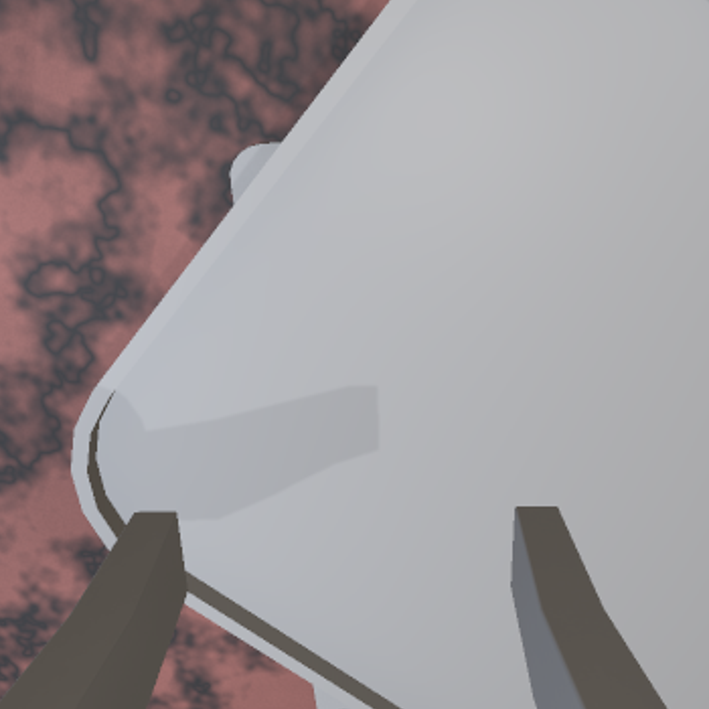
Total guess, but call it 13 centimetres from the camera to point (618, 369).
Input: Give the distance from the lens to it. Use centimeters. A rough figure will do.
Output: ~22 centimetres
